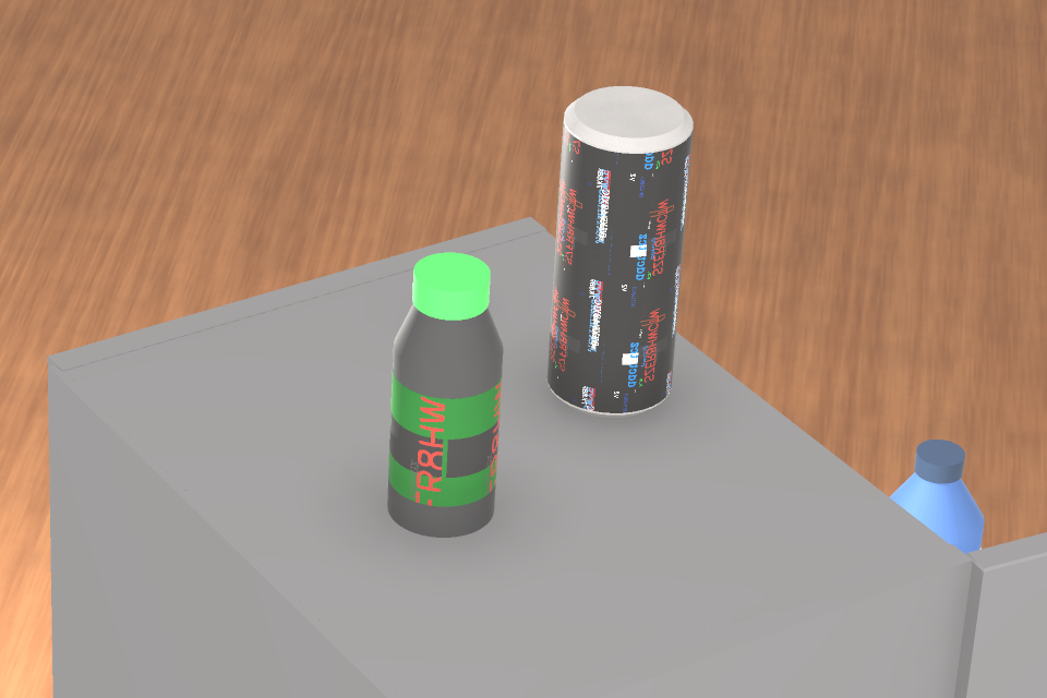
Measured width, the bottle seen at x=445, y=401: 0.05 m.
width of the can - 0.06 m
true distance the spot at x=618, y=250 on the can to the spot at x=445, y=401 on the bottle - 0.14 m
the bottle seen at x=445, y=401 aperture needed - 0.05 m
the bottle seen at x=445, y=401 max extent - 0.14 m
